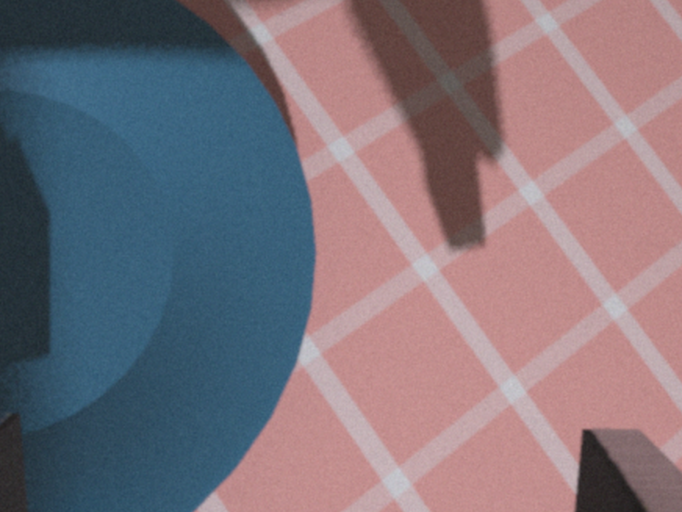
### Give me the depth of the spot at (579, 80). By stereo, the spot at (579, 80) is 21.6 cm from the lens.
21.6 cm

